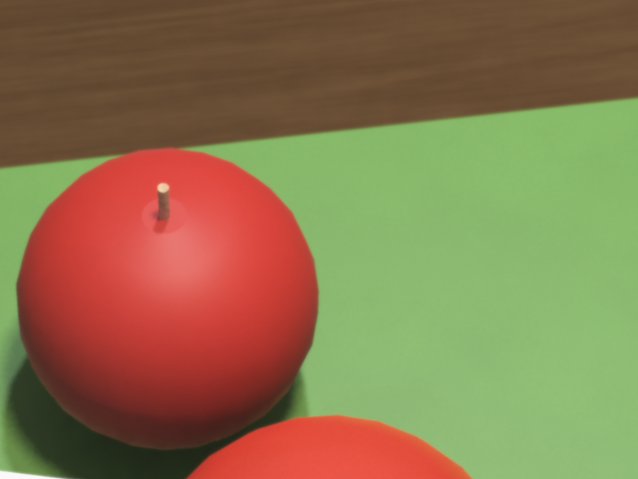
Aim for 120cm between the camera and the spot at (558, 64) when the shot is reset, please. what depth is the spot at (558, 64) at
107.7cm, roughly.
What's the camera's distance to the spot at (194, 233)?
The spot at (194, 233) sits about 64.5cm away.
